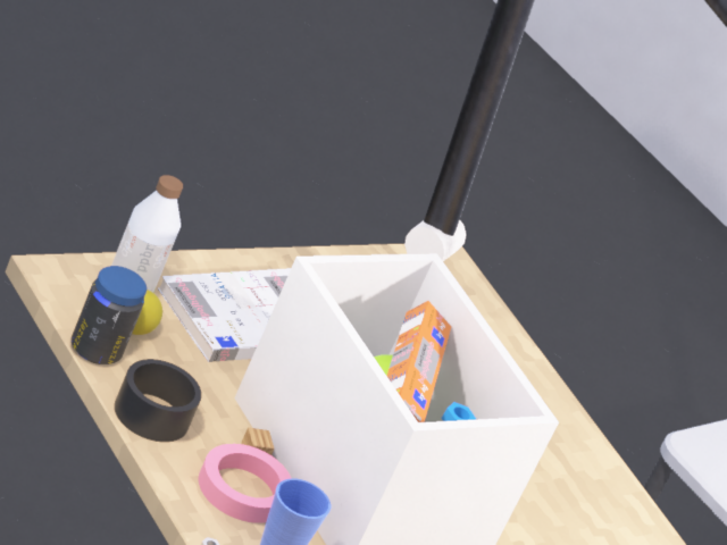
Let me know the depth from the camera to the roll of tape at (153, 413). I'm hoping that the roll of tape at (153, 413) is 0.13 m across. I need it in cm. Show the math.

True size ≈ 8.9 cm
Edge pixels: (122, 385), (193, 415)
Size in the image = √((193 − 122)² + (415 − 385)²) = 77 px
Focal length ≈ 3140 px
Depth = focal length × true size / size in the image = 3140 × 8.9 / 77 = 362.9 cm
